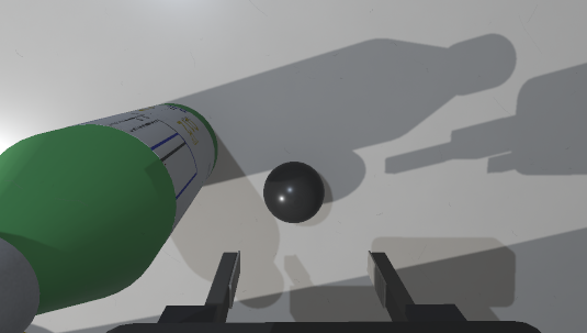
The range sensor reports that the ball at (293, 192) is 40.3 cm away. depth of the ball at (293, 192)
40.3 cm
